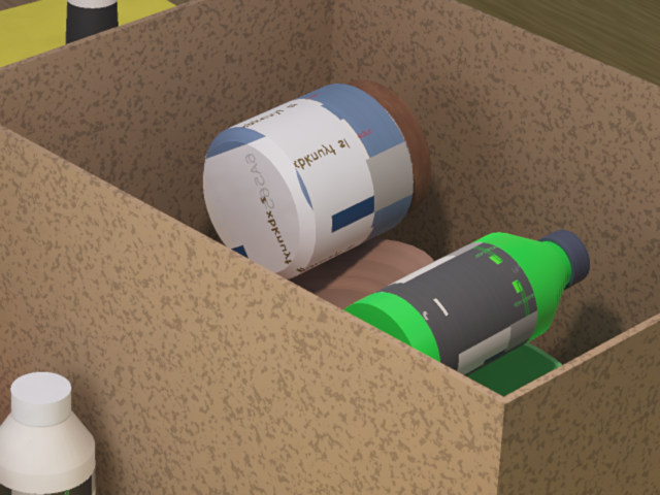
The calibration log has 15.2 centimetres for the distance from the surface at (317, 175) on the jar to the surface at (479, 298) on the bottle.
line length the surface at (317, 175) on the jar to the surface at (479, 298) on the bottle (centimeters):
15.2
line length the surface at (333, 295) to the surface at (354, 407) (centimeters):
29.3
